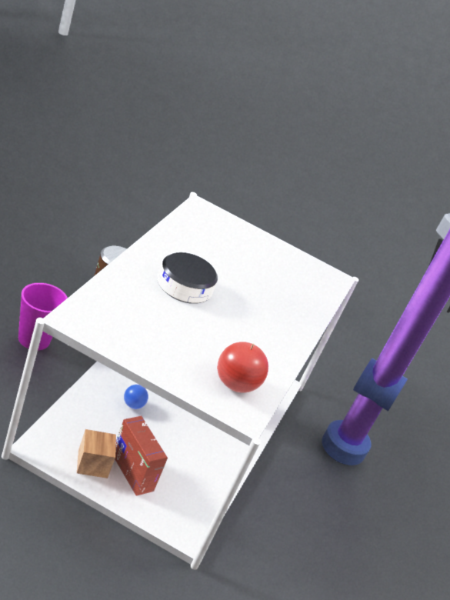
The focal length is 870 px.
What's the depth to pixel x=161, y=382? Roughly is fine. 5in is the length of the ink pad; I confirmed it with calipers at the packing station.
43in
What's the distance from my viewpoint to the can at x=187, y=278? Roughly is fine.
49in
